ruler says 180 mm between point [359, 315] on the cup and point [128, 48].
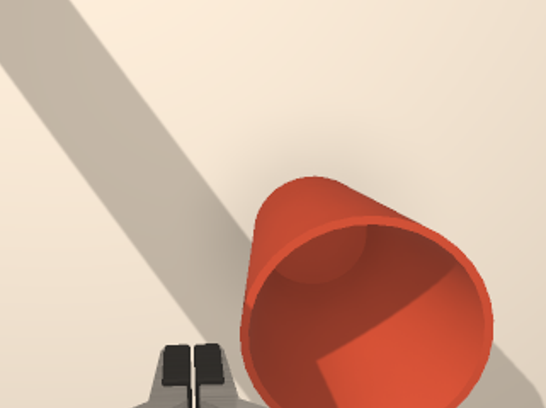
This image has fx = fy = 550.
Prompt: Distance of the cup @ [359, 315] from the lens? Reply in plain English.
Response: Measured from the camera, the cup @ [359, 315] is 289 mm away.

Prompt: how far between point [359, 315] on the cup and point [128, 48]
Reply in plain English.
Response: From point [359, 315] on the cup to point [128, 48] it is 180 mm.

